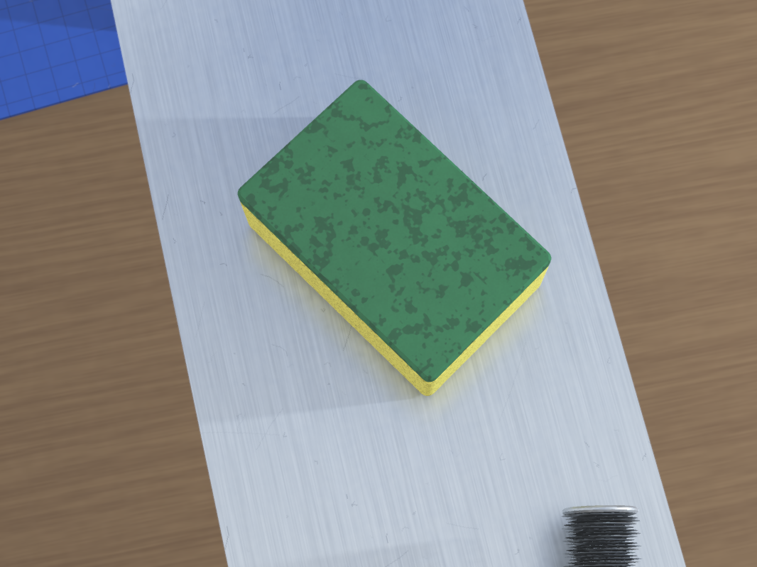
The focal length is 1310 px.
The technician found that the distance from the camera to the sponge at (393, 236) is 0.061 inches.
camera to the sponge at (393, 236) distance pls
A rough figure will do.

That 0.061 inches doesn't fit this picture. I'd estimate 17 inches.

